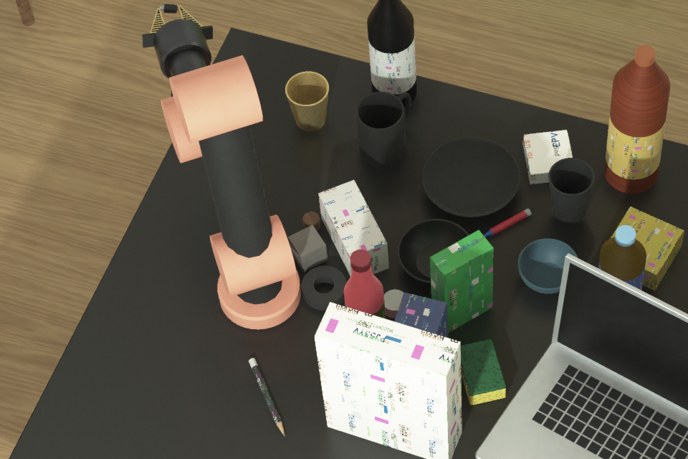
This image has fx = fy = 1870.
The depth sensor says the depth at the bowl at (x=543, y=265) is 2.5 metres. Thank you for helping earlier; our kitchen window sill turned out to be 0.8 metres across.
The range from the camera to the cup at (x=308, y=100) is 2.7 metres.
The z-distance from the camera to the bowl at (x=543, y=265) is 2.5 metres.
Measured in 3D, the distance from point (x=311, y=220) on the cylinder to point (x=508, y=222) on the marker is 0.3 metres.
